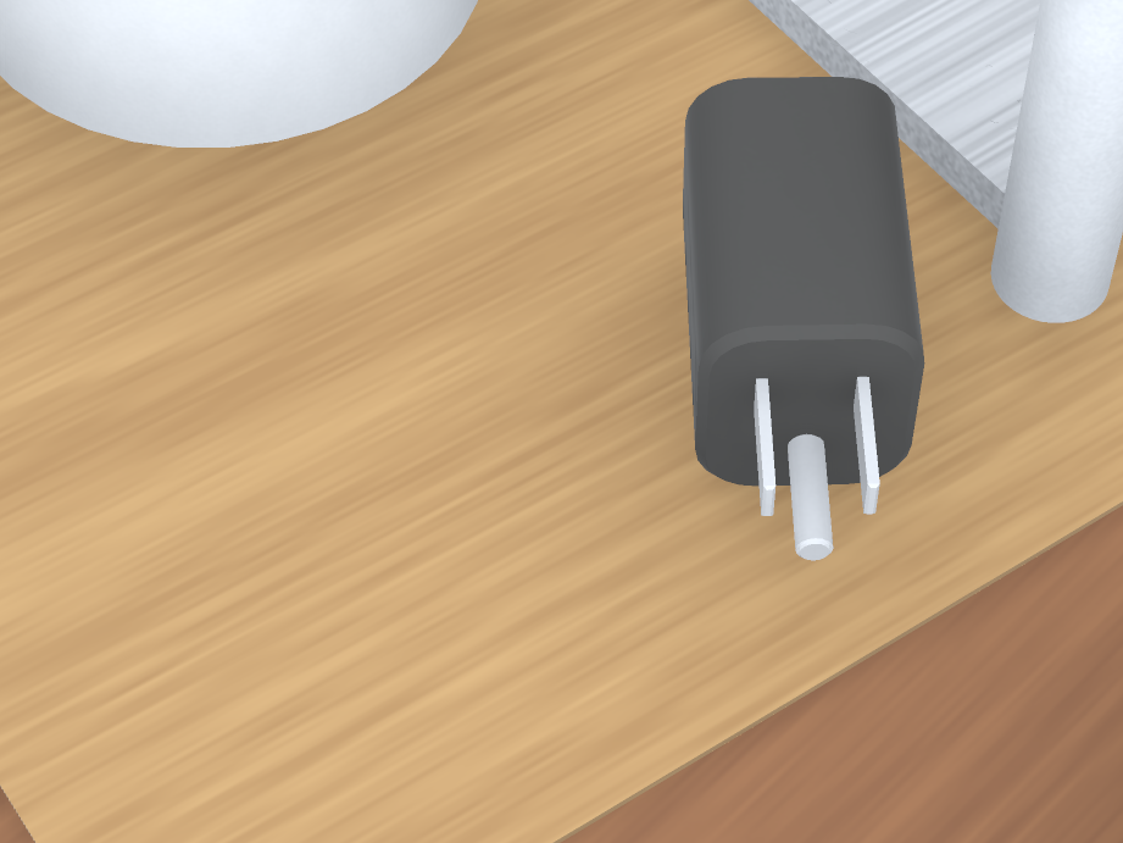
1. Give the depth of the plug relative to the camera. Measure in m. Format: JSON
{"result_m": 0.316}
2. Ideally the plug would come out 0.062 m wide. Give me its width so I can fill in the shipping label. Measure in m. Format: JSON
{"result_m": 0.029}
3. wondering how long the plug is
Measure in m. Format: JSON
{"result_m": 0.065}
